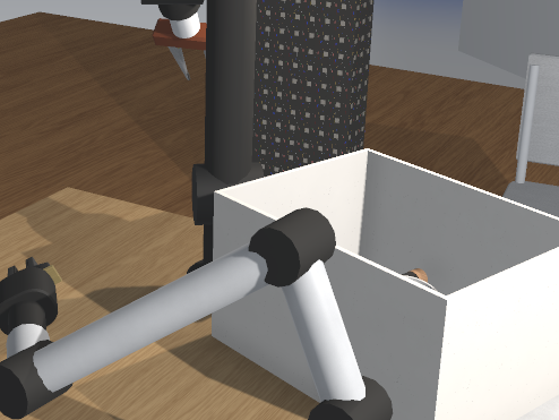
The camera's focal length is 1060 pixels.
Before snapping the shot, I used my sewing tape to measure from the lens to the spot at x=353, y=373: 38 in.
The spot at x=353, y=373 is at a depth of 38 in.
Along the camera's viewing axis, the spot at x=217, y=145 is 53.7 in out.
